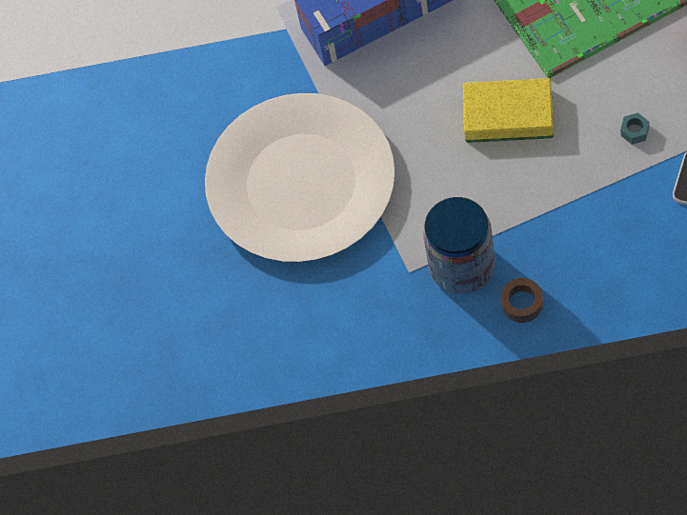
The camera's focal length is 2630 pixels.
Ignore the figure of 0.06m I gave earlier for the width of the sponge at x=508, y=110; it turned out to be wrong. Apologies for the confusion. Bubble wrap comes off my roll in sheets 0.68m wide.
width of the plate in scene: 0.23m
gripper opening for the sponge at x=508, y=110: 0.08m
